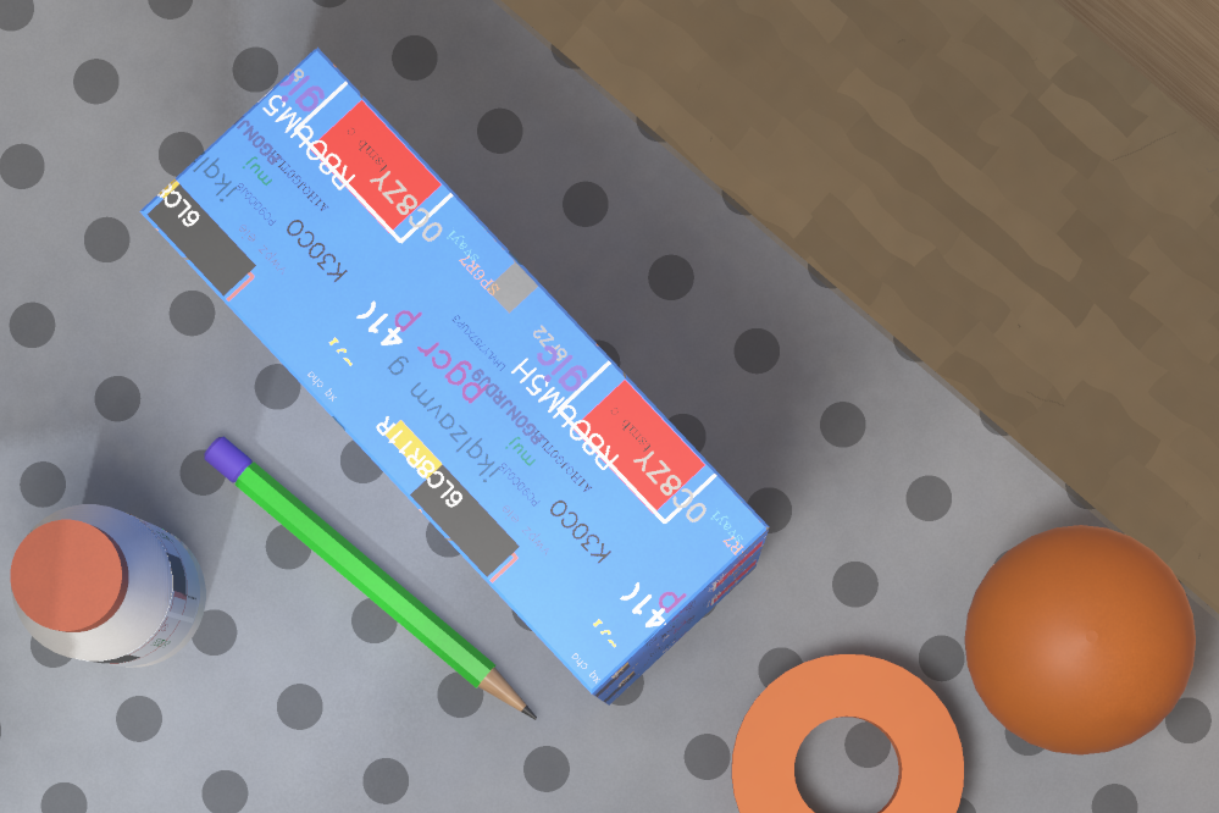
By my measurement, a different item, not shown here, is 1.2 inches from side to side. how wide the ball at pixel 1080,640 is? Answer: 2.6 inches
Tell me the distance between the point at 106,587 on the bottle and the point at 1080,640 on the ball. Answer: 10.8 inches
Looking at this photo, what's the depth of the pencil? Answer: 45.3 inches
